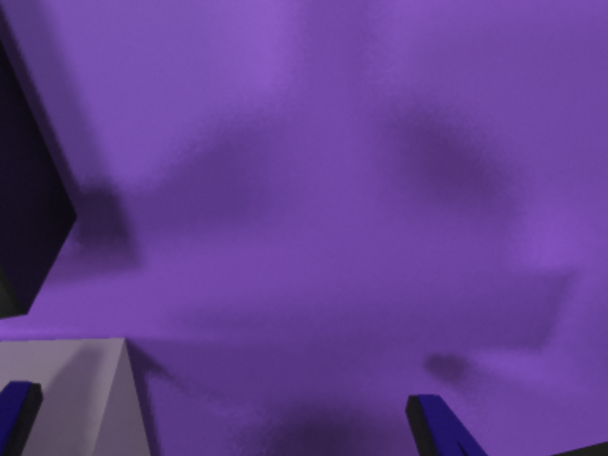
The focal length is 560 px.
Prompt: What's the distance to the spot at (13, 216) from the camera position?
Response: 8.5cm.

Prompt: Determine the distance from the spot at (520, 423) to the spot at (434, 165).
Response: 8.1cm.

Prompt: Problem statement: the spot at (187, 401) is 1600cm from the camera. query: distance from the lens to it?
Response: About 14.3cm, going by the photo. Is 1600cm a typo?

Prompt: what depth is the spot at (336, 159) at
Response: 10.9cm.

